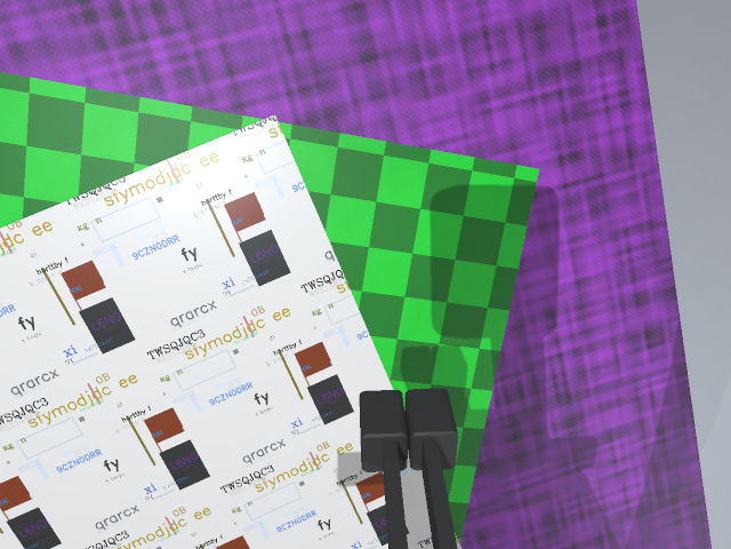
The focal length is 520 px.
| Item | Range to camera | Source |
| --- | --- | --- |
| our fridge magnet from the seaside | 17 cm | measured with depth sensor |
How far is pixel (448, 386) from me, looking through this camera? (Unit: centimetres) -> 22.7
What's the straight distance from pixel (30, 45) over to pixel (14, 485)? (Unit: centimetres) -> 16.8
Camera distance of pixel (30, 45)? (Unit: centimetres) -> 18.1
